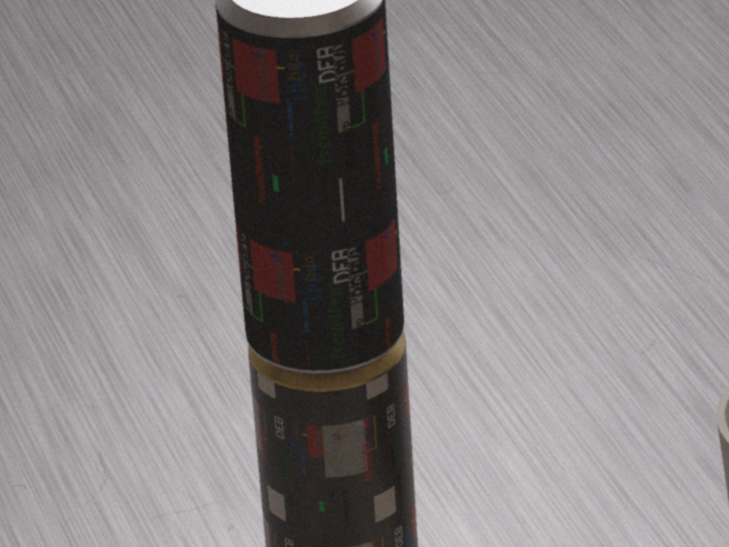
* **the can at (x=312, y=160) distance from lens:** 41.4 in
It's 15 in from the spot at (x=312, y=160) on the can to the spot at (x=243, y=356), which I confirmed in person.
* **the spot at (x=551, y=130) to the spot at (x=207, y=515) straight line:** 13 in
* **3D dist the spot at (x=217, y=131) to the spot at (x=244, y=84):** 21.3 in
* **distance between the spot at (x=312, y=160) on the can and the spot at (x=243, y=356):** 15 in
